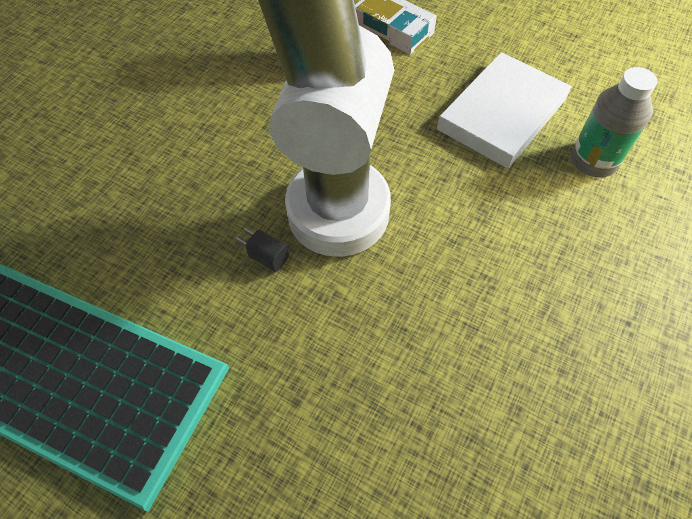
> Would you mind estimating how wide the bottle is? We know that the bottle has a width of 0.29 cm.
Roughly 5 cm. The 0.29 cm figure must have the wrong number or unit.
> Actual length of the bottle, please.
About 12 cm.
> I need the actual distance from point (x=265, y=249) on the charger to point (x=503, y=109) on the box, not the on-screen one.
About 31 cm.
